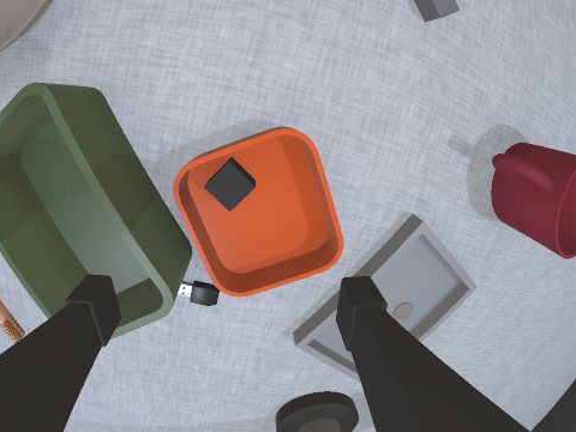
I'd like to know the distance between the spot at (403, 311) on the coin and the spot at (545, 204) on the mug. 5.8 inches.
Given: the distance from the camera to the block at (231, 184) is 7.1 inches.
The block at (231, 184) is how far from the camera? 7.1 inches.
